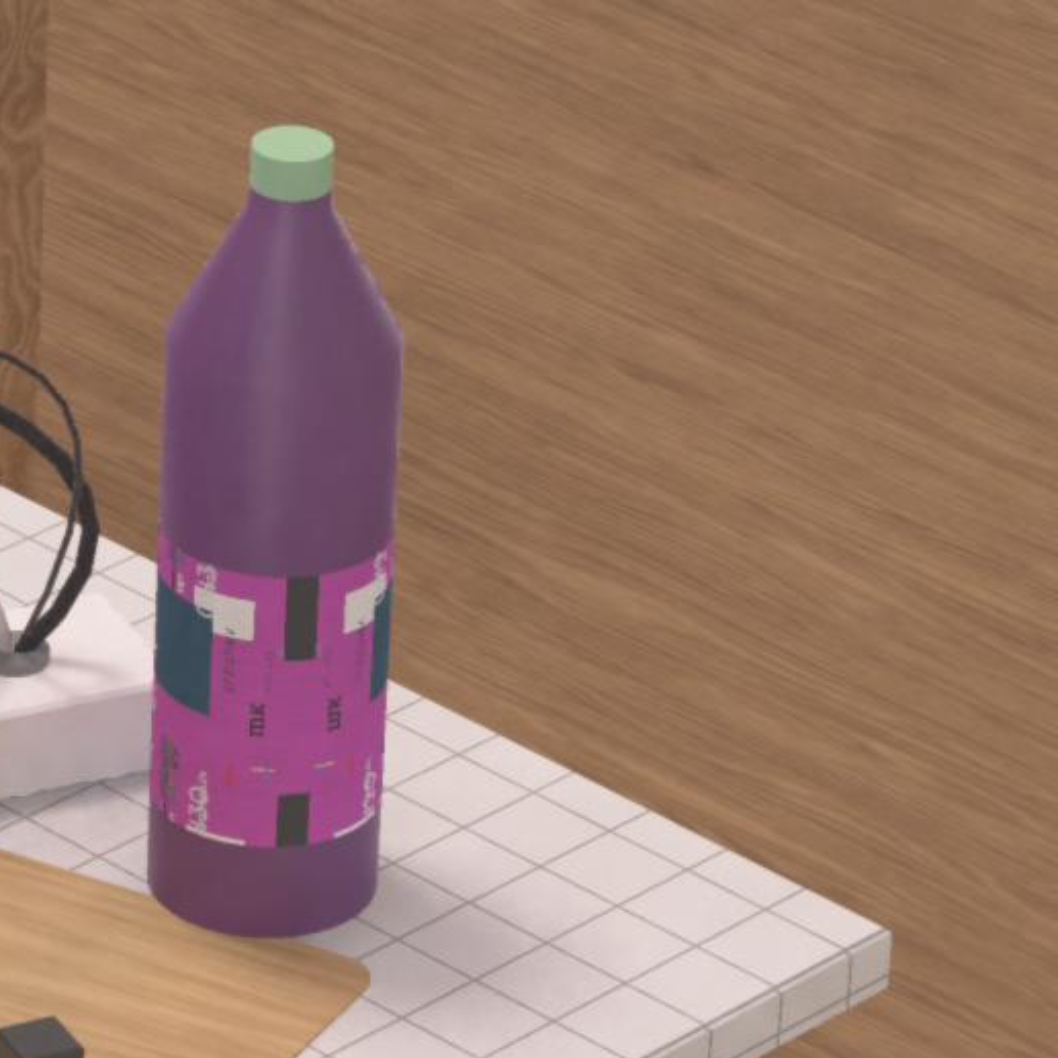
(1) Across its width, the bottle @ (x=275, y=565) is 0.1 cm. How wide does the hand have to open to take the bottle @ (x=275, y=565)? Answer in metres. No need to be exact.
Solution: Roughly 0.1 m. The 0.1 cm figure must have the wrong number or unit.
